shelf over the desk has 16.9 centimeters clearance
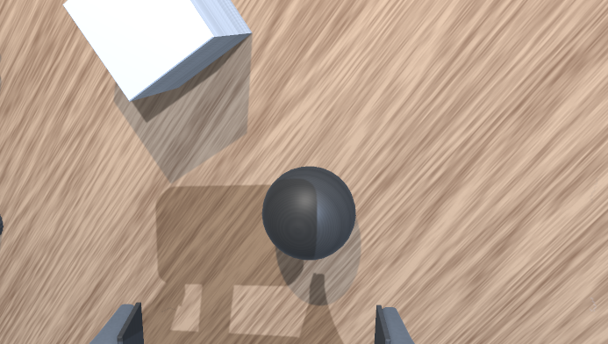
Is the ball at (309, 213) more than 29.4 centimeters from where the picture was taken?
no

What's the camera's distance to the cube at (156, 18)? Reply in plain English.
Somewhere near 21.6 centimeters.

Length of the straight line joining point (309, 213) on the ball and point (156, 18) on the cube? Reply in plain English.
10 centimeters

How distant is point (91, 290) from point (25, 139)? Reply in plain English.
It's about 9.4 centimeters.

